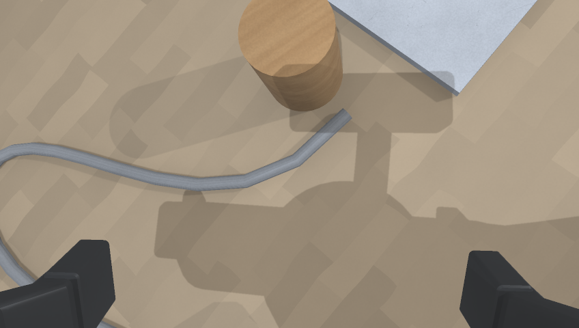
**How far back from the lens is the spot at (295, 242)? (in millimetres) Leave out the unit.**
195

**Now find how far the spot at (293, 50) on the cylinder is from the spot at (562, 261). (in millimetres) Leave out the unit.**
142

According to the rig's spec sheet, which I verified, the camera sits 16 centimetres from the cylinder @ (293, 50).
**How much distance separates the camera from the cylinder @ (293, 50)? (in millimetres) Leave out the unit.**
160

